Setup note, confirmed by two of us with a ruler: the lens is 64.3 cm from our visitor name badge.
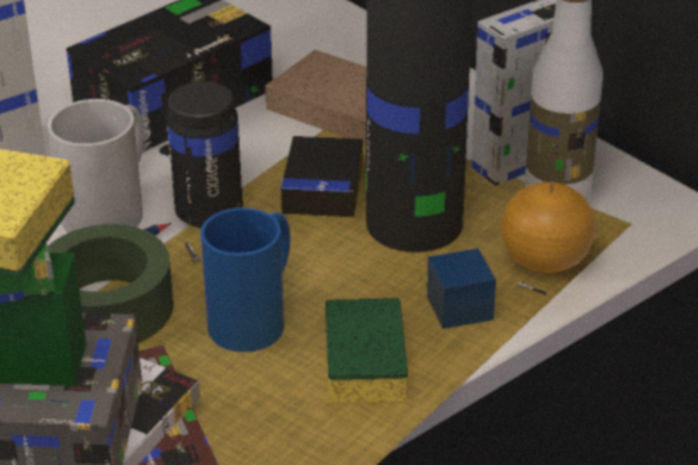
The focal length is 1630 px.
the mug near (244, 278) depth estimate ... 130 cm
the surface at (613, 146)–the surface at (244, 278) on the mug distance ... 49.2 cm
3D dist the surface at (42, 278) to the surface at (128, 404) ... 15.4 cm
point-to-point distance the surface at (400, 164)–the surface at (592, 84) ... 17.9 cm
